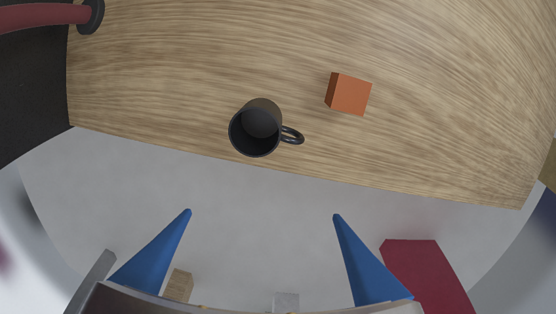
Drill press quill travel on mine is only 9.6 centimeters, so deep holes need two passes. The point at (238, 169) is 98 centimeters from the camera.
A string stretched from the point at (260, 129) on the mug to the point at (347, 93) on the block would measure 11.6 centimeters.
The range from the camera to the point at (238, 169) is 98 centimeters.
